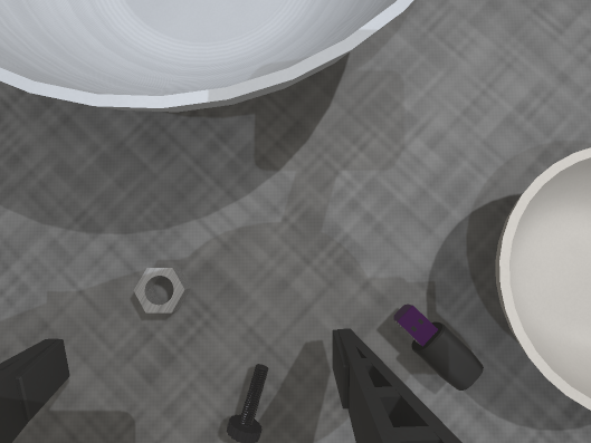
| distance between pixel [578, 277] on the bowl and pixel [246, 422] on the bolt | 13.1 cm |
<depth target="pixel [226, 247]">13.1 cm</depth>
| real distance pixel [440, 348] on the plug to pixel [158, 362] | 10.1 cm |
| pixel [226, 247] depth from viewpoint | 13.1 cm |
